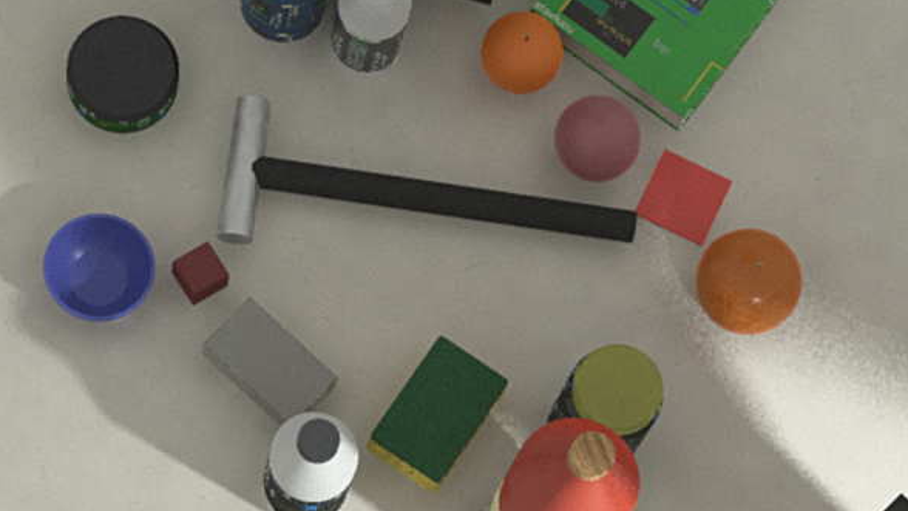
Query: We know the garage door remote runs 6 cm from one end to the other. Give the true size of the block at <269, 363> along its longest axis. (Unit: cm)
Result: 9
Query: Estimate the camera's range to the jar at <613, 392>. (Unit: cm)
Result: 253
